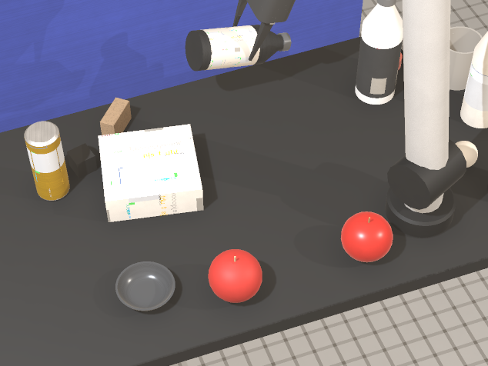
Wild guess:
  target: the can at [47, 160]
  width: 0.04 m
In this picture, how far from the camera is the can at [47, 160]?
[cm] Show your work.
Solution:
Actual size ≈ 5.0 cm
Endpoints: (31, 164), (63, 157)
Apparent size = √((63 − 31)² + (164 − 157)²) = 33 px
Focal length ≈ 1040 px
Distance from the camera = focal length × actual size ÷ apparent size = 1040 × 5.0 ÷ 33 = 157.6 cm
